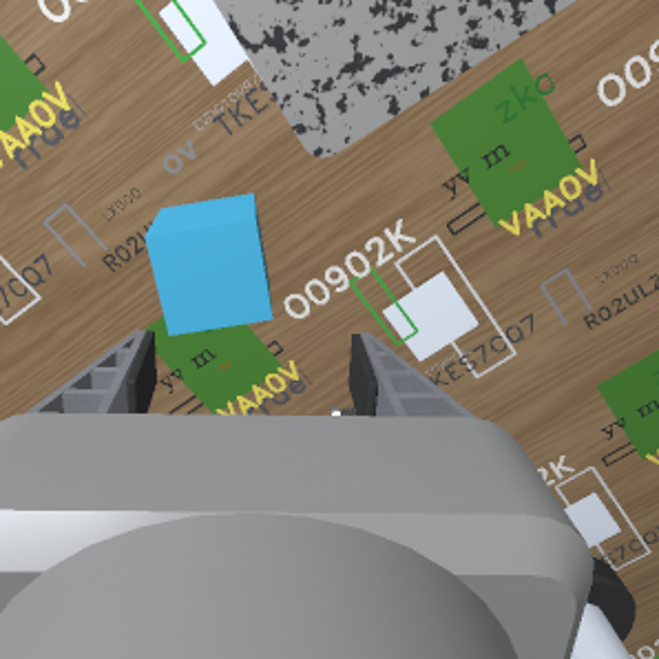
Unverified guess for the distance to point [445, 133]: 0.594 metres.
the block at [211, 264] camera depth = 0.261 metres
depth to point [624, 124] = 0.313 metres
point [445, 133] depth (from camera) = 0.301 metres
